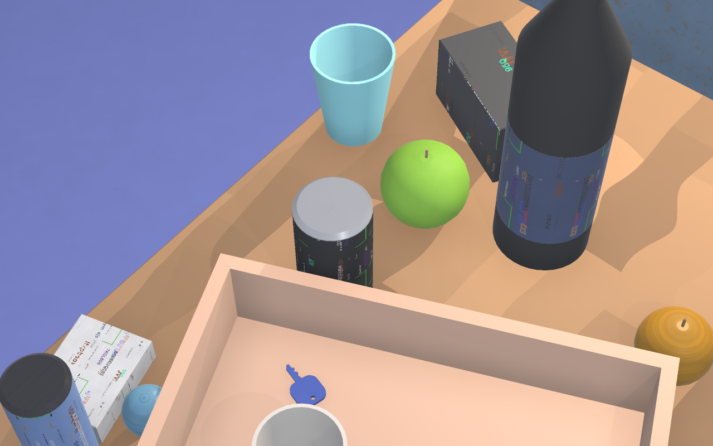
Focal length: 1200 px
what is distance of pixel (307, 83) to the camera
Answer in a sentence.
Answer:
The distance from the camera to pixel (307, 83) is 253 cm.
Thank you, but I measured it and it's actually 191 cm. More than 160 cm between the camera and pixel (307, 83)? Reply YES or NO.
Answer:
YES
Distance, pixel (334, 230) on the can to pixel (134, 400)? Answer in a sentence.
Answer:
Measured in 3D, the distance from pixel (334, 230) on the can to pixel (134, 400) is 16 cm.
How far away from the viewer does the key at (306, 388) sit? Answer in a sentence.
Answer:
The z-distance from the camera to the key at (306, 388) is 76 cm.
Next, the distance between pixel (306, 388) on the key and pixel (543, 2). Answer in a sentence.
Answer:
The segment joining pixel (306, 388) on the key and pixel (543, 2) has a length of 42 cm.
